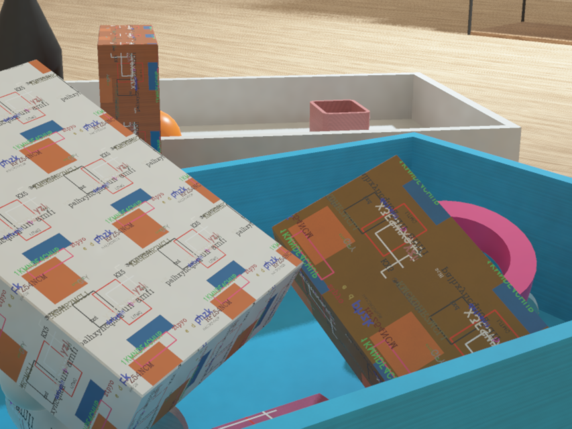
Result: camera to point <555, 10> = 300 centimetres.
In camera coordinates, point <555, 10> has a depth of 300 centimetres.
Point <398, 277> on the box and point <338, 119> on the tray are 76 centimetres apart.
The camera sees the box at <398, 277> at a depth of 54 centimetres.
